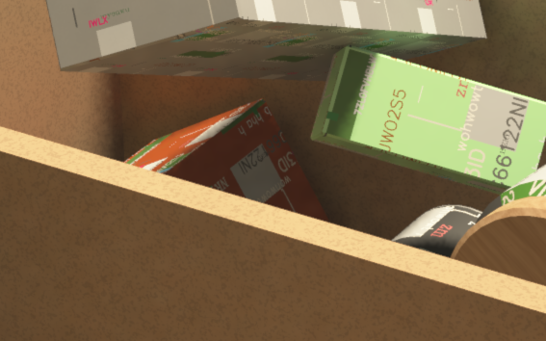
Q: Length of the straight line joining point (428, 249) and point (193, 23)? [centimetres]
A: 17.8 centimetres
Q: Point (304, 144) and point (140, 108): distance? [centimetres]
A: 7.8 centimetres
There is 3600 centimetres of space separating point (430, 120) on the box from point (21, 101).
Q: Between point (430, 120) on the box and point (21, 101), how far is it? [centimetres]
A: It looks closer to 21.1 centimetres, so I'd double-check that 3600 centimetres.
